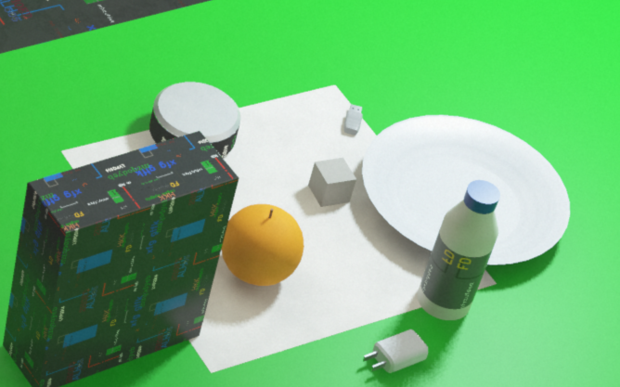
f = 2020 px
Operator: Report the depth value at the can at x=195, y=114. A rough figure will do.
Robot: 1.9 m.
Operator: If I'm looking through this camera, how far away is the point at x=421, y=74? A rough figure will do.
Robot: 2.1 m.
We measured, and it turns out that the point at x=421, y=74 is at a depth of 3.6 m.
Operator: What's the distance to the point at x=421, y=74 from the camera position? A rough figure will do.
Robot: 3.6 m.
